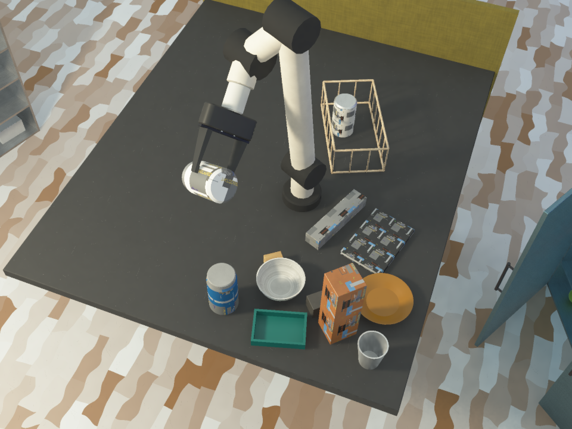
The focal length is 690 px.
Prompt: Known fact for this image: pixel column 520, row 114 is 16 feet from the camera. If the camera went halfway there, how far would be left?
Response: 8 feet

